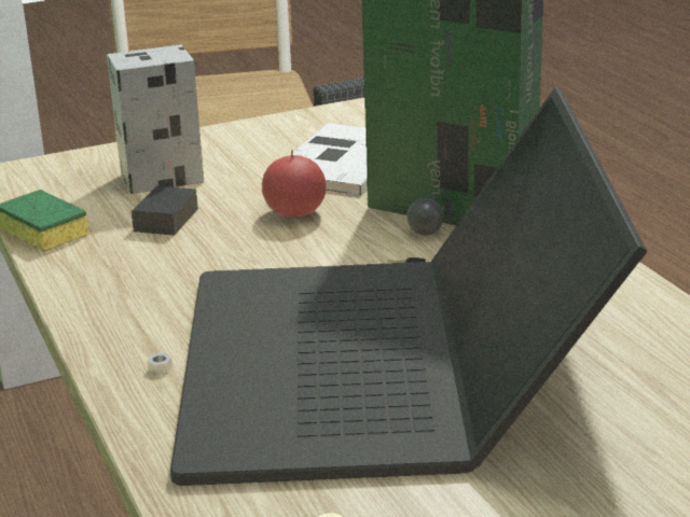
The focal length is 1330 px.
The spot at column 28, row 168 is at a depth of 64.7 in.
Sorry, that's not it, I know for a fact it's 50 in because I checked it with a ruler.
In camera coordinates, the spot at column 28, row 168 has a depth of 50 in.
